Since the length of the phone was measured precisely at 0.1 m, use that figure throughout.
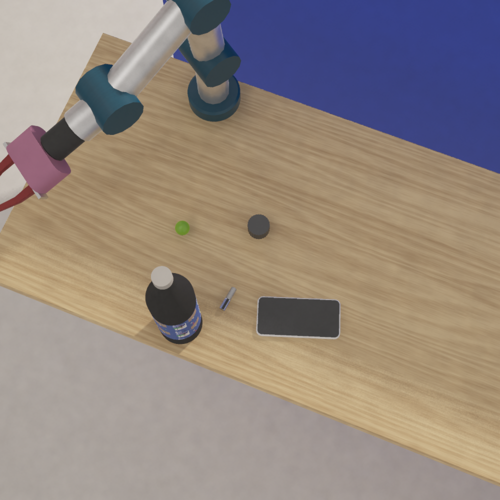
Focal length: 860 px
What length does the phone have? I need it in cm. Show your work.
Real span ~ 10.0 cm, as given
Answer: 10.0 cm
